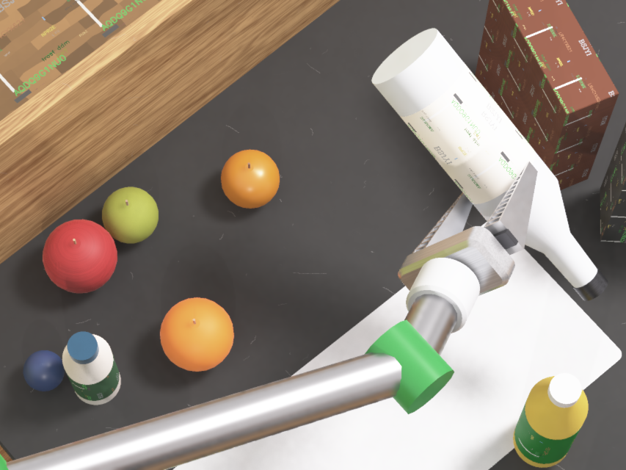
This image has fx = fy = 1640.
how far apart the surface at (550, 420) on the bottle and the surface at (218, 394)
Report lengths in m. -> 0.36 m
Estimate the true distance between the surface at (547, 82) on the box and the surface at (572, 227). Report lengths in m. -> 0.22 m
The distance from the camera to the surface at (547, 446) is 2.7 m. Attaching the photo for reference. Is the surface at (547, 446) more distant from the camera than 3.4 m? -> No
